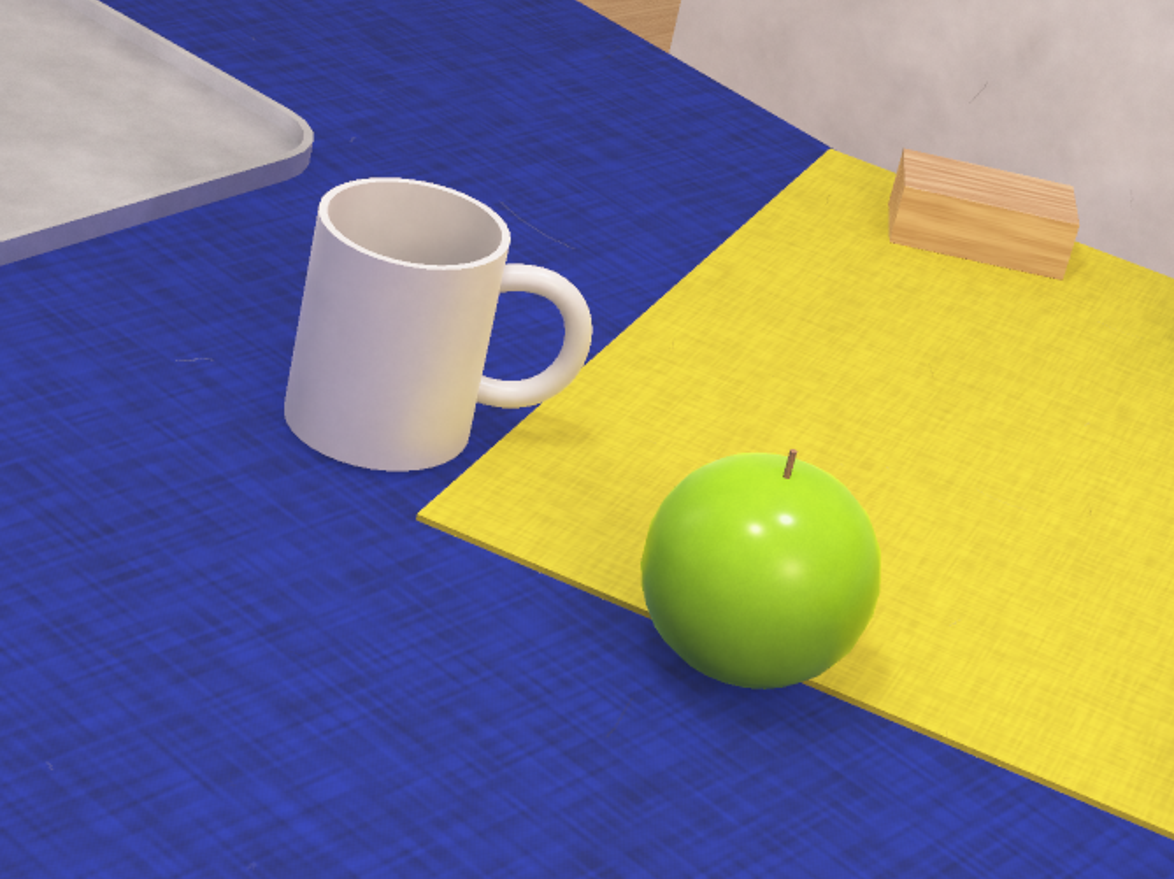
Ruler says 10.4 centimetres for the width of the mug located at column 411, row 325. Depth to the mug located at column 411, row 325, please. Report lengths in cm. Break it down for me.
Physical size: about 10.4 cm, as given
Endpoints: (302, 308), (584, 358)
Apparent size = sqrt((584 - 302)^2 + (358 - 308)^2) = 286 px
Focal length: about 2780 px
Depth = focal length * physical size / apparent size = 2780 * 10.4 / 286 = 101.1 cm
